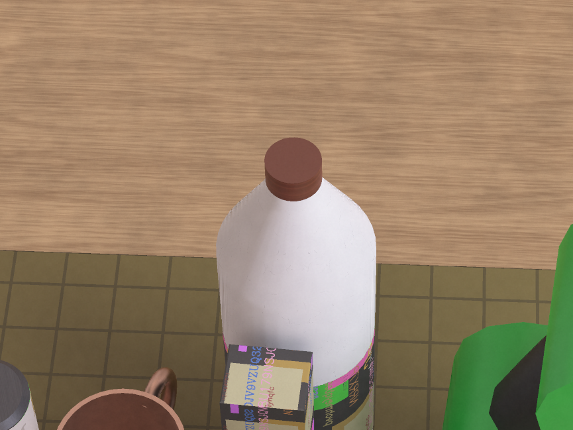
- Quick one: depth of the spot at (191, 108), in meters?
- about 2.5 m
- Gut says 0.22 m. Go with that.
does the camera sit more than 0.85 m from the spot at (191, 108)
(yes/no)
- yes
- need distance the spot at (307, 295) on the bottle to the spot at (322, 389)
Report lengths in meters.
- about 0.09 m
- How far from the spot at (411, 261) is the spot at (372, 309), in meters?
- about 1.12 m
